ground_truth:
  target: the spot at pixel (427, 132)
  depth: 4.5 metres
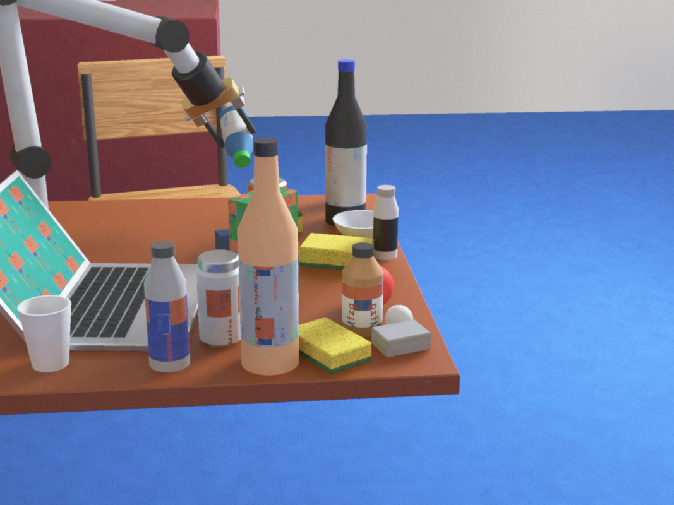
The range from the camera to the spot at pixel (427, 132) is 4.5 metres.
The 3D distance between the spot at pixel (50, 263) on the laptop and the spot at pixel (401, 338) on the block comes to 0.44 metres.
